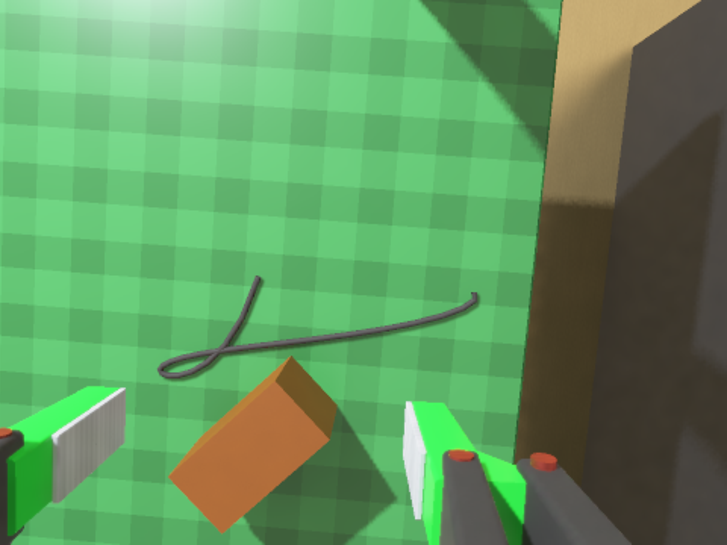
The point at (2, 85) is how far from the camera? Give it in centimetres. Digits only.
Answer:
39.2
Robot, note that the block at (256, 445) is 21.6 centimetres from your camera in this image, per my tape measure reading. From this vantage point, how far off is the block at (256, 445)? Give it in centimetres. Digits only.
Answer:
21.6
